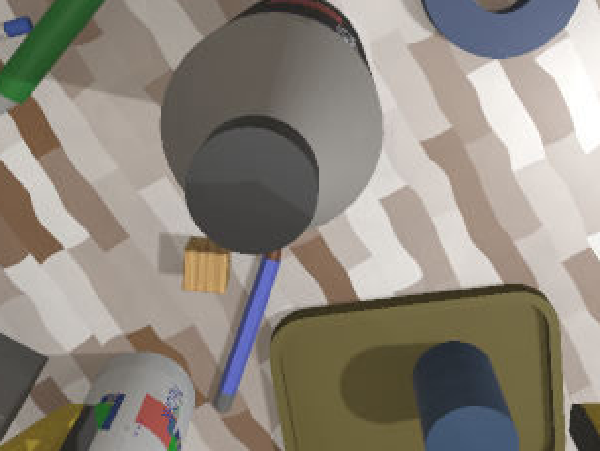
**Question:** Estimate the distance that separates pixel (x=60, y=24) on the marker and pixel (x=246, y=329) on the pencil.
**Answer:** 0.174 m

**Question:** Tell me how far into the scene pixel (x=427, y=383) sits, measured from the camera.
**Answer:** 0.384 m

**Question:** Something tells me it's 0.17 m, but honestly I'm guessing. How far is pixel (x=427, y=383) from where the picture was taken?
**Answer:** 0.384 m

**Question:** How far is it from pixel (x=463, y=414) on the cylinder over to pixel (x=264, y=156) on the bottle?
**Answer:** 0.223 m

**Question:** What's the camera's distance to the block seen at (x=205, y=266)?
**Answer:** 0.378 m

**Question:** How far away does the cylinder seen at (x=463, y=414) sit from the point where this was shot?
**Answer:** 0.351 m

